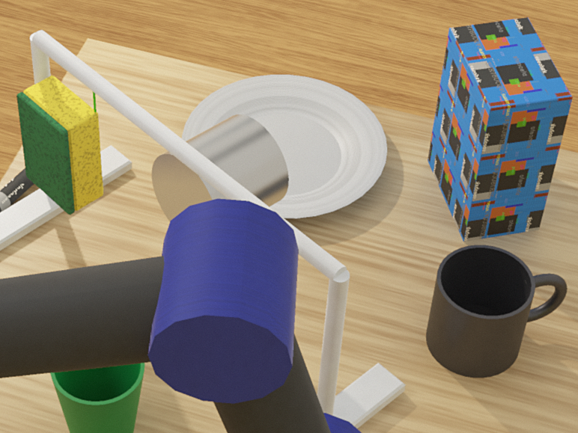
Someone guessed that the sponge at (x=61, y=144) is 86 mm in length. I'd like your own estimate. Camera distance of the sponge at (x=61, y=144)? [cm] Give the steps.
Actual span ≈ 11.6 cm
Edges: (53, 76), (70, 214)
Apparent span = √((70 - 53)² + (214 - 76)²) = 139 px
Focal length ≈ 1500 px
Depth = focal length · actual span / apparent span = 1500 · 11.6 / 139 = 125.2 cm
